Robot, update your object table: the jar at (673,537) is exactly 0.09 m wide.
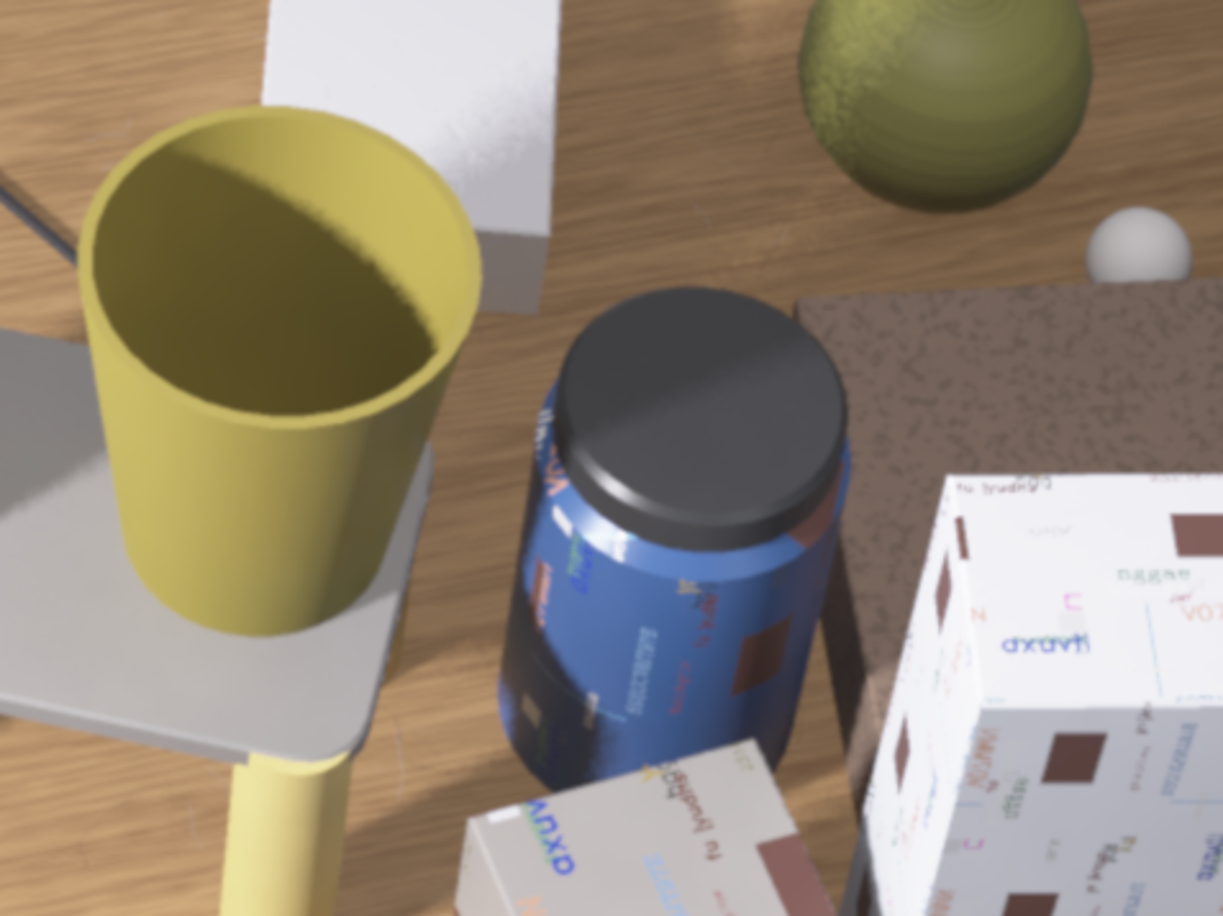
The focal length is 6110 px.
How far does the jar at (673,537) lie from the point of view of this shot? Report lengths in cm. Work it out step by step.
Physical size = 9.0 cm (as stated)
Opposite edges: (524, 523), (828, 571)
Size in the image = √((828 - 524)² + (571 - 523)²) = 308 px
Depth = focal length · physical size / size in the image = 6110 · 9.0 / 308 = 178.5 cm
